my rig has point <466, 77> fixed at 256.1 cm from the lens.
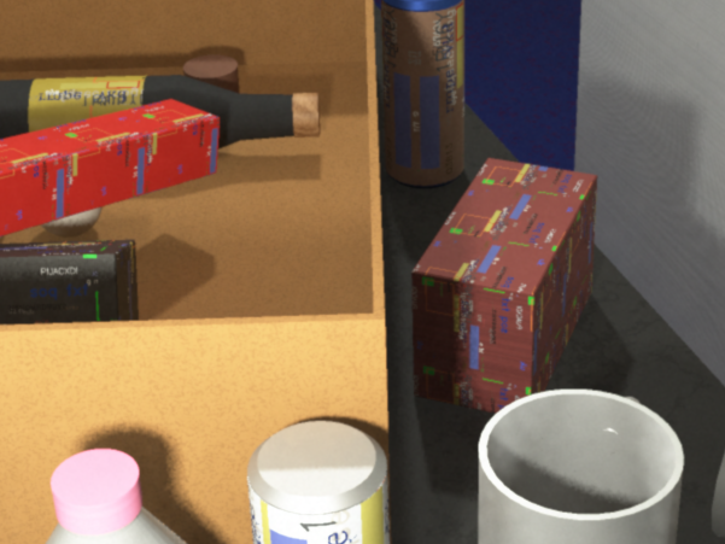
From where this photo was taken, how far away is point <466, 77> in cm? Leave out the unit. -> 256.1
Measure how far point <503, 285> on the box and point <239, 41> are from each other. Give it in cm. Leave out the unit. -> 47.2
